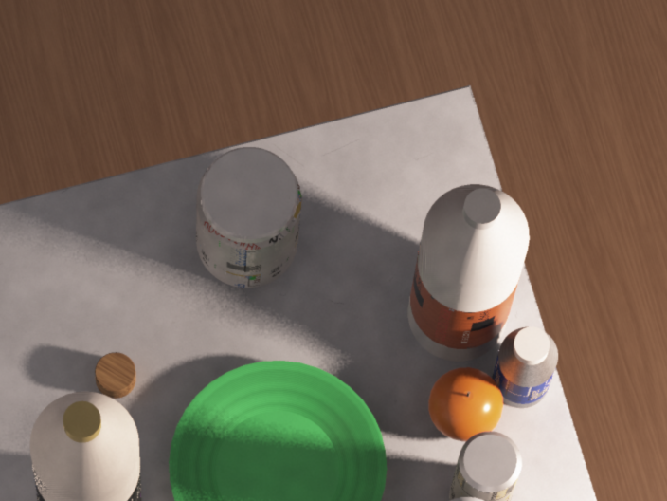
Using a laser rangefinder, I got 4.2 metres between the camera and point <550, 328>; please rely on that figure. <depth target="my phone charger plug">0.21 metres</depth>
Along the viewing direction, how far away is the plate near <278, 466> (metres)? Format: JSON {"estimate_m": 3.49}
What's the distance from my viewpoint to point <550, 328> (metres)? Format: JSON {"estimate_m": 4.2}
